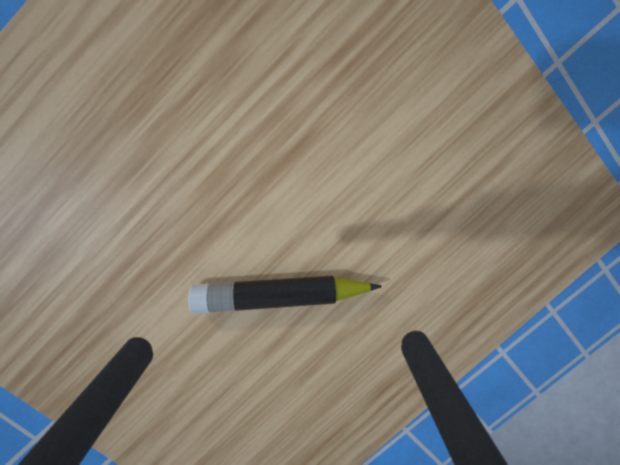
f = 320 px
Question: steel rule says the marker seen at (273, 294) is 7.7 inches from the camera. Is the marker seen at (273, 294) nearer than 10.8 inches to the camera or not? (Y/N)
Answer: Y.

